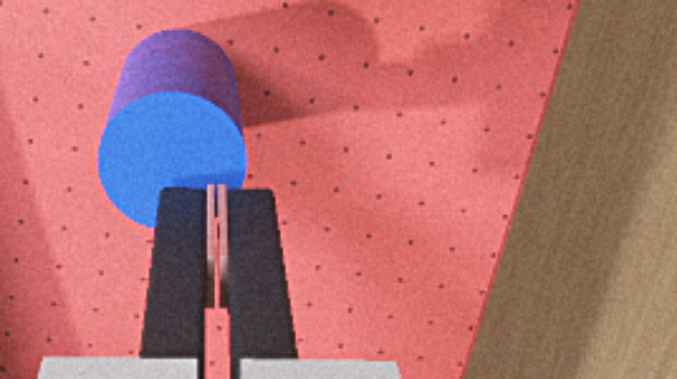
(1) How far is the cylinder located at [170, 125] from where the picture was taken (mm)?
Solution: The camera sees the cylinder located at [170, 125] at a depth of 149 millimeters.
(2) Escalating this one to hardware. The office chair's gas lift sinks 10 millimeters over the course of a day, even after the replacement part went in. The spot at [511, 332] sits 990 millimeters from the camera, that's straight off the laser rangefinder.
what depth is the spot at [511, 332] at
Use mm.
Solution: The camera sees the spot at [511, 332] at a depth of 990 millimeters.
